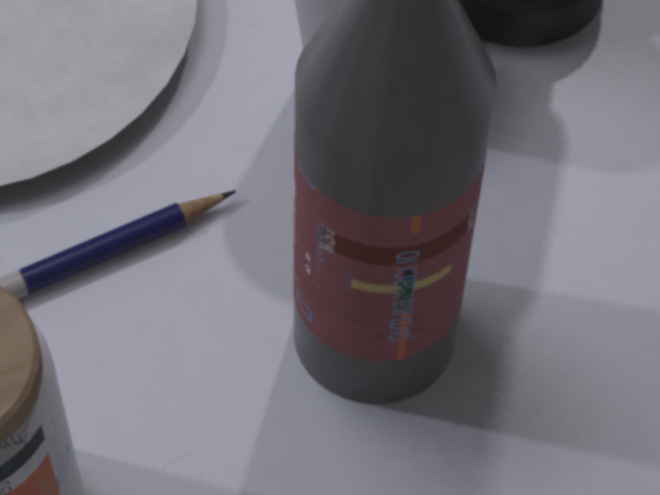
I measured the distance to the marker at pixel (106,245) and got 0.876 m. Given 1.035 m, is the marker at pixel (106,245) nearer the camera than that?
yes

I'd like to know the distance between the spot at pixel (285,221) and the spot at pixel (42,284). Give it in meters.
0.137 m

